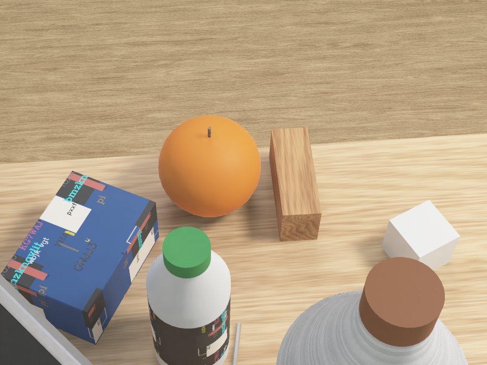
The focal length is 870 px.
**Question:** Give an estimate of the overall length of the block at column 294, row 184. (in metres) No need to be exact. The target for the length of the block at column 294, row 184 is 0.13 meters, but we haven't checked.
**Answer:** 0.09 meters.

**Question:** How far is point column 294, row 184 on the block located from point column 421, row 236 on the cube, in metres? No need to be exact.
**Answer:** 0.11 meters.

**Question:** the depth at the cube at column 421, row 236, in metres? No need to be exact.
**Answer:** 0.66 meters.

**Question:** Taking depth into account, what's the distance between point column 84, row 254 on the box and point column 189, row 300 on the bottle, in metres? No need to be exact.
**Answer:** 0.12 meters.

